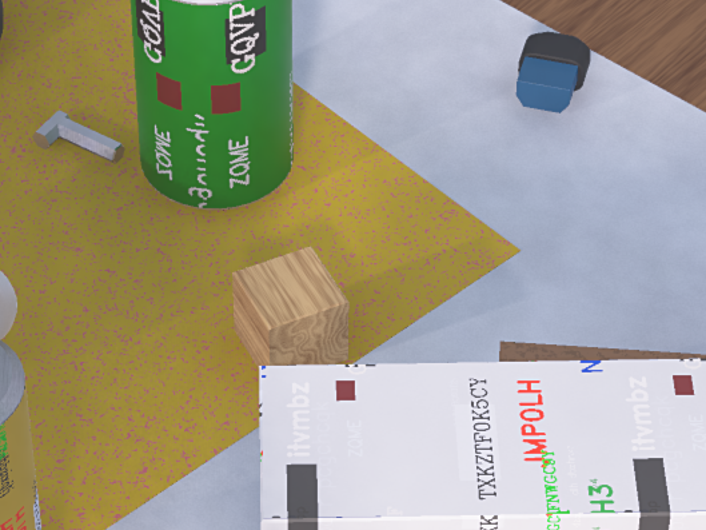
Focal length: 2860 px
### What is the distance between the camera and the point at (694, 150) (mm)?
It's about 1244 millimetres away.

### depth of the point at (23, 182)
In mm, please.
Somewhere near 1226 millimetres.

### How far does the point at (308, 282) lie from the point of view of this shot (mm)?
That's 1137 millimetres.

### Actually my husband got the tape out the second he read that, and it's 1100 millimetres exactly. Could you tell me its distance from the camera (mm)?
The camera is 1100 millimetres from the point at (308, 282).

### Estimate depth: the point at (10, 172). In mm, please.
1191 millimetres from the camera.

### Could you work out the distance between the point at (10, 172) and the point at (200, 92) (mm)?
I get 110 millimetres.

